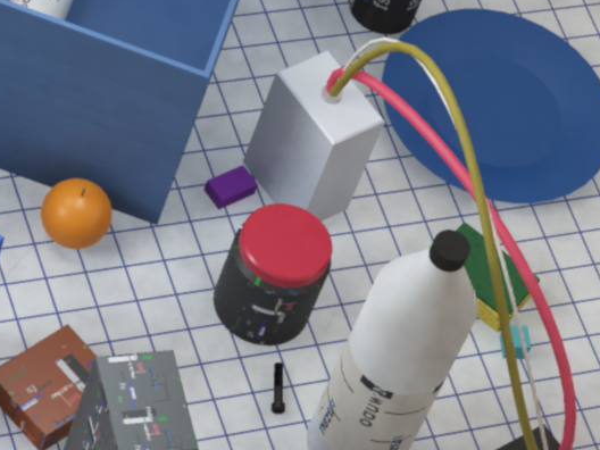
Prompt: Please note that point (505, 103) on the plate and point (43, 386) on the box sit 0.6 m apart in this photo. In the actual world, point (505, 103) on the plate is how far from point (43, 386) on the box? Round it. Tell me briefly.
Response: It's 0.6 m, as stated.

